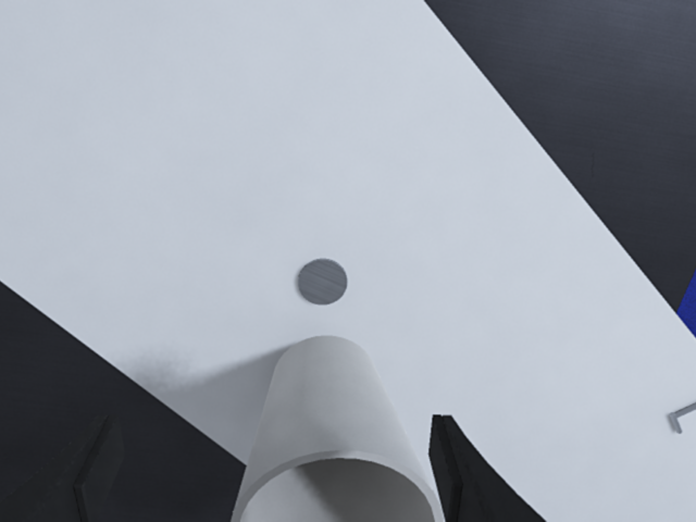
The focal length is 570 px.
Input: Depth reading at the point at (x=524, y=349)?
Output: It's 27.7 cm away.
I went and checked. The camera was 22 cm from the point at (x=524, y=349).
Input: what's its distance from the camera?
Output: The camera is 22 cm from the point at (x=524, y=349).
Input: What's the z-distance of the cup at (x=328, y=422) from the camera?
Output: The depth is 15.2 cm.
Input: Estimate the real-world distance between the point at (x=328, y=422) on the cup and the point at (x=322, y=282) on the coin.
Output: Straight line: 6 cm.
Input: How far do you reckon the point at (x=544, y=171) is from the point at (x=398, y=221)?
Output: I get 5.2 cm.
